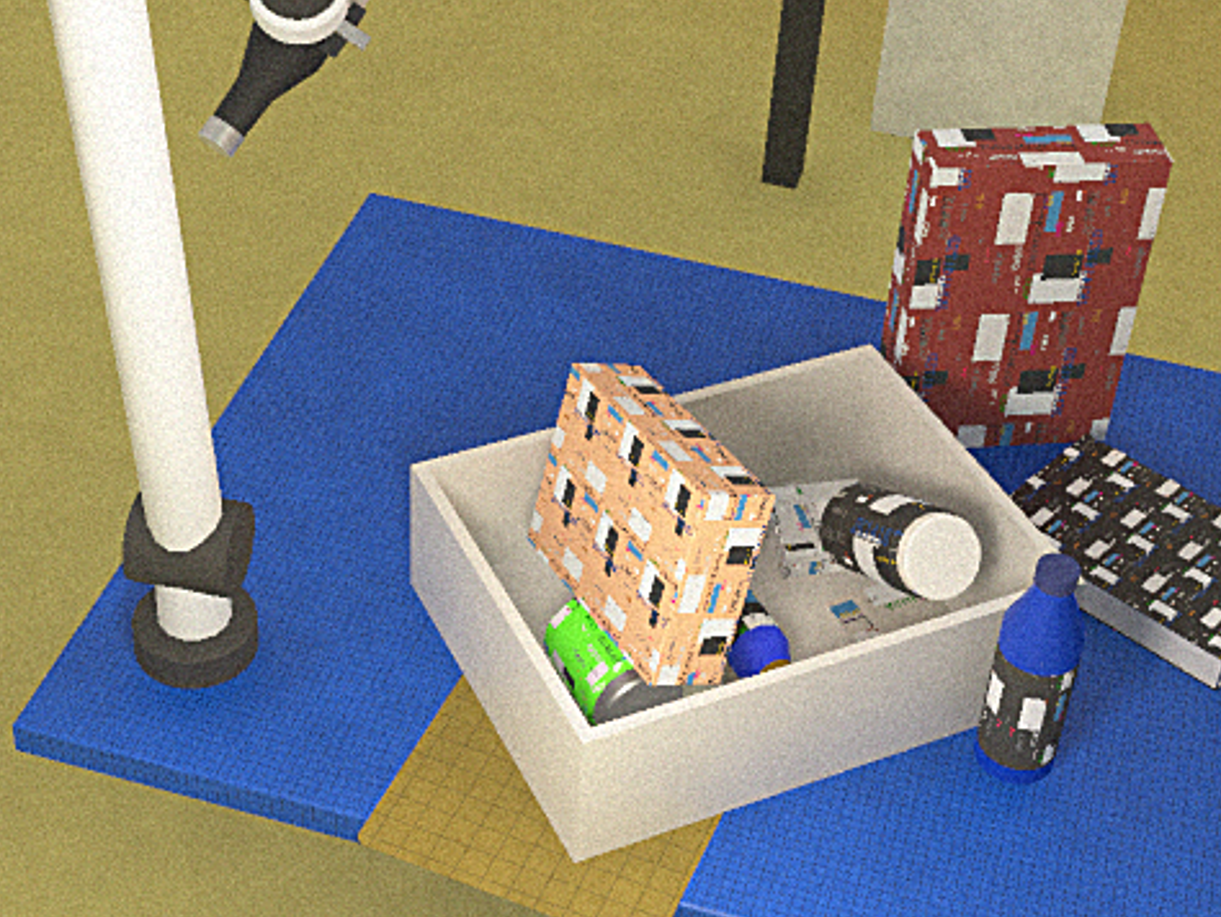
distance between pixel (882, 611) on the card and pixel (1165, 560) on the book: 0.23 meters
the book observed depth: 1.82 meters
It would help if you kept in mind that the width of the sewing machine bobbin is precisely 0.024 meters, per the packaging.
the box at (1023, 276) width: 0.2 meters
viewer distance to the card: 1.79 meters
